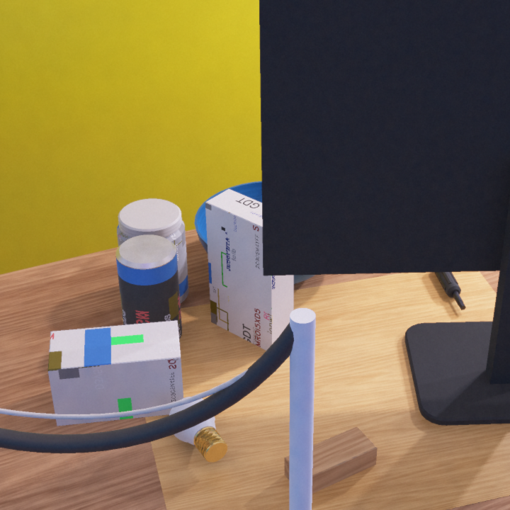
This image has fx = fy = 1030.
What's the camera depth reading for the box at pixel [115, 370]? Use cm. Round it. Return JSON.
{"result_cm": 104}
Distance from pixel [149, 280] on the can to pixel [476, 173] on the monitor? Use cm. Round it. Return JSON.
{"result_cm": 37}
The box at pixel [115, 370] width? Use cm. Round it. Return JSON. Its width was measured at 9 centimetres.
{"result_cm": 9}
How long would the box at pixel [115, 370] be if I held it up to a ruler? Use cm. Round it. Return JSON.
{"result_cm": 13}
